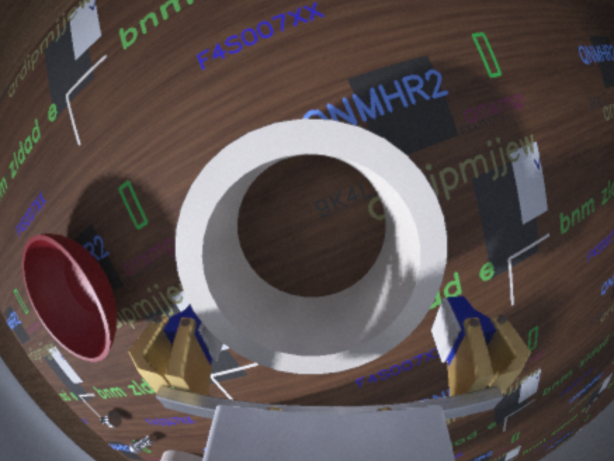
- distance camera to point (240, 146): 79 mm
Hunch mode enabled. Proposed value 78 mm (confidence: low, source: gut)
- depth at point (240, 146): 79 mm
